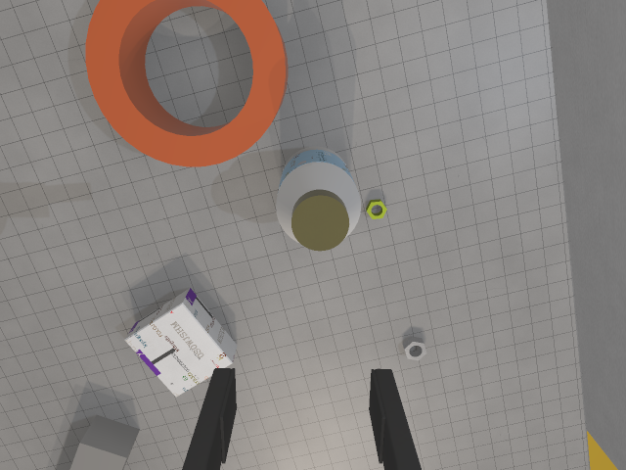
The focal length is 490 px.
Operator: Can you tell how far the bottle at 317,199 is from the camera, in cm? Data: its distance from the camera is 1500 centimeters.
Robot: Roughly 24.6 centimeters. The 1500 centimeters figure must have the wrong number or unit.
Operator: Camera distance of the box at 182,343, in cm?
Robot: ~35.7 centimeters
